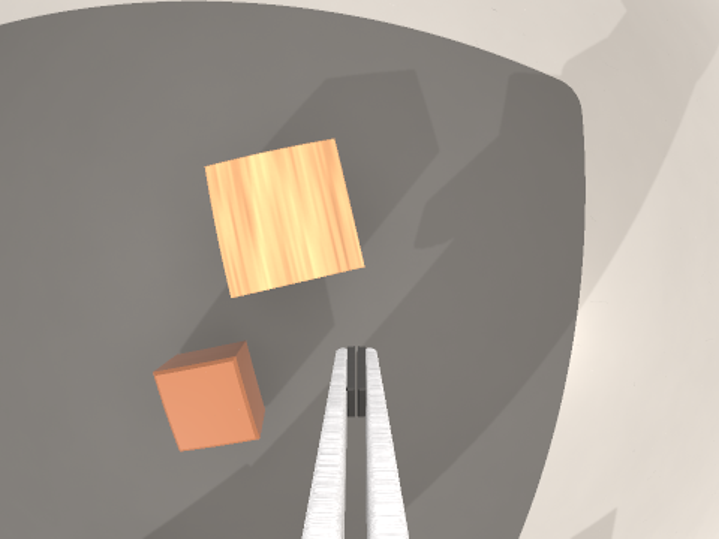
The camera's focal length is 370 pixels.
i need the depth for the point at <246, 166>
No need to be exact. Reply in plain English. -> The z-distance from the camera to the point at <246, 166> is 10 centimeters.
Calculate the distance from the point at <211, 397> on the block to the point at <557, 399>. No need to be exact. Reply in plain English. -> The 3D distance between the point at <211, 397> on the block and the point at <557, 399> comes to 16 centimeters.
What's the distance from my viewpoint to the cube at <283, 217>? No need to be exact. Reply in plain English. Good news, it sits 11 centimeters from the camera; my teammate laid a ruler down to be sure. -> Along the camera's viewing axis, the cube at <283, 217> is 11 centimeters out.
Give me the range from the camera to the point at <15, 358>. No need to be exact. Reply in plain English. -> The camera sees the point at <15, 358> at a depth of 13 centimeters.
